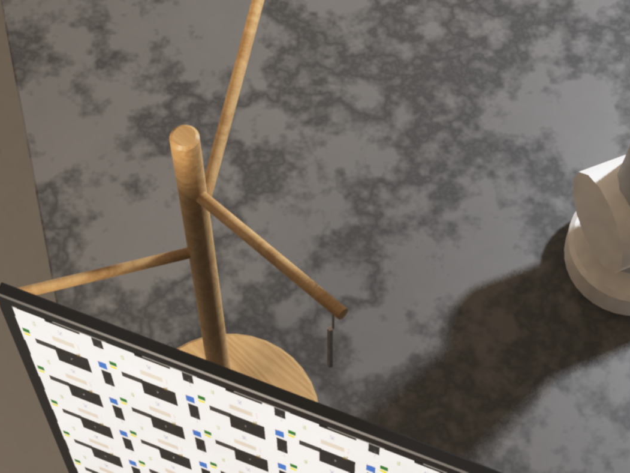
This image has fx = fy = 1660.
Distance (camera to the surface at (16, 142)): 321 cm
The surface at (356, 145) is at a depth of 200 cm.
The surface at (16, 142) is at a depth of 321 cm.
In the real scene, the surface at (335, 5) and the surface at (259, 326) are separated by 45 cm, point to point.
